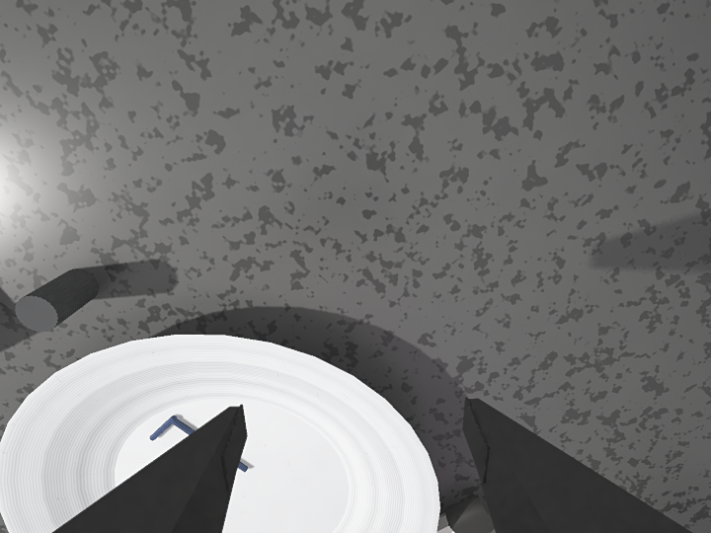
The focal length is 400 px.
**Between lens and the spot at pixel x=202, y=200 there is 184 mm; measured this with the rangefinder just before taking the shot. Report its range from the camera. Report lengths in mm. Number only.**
184

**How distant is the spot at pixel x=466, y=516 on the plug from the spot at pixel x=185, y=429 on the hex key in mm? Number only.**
175

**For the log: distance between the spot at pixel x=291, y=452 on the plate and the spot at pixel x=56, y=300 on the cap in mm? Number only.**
145

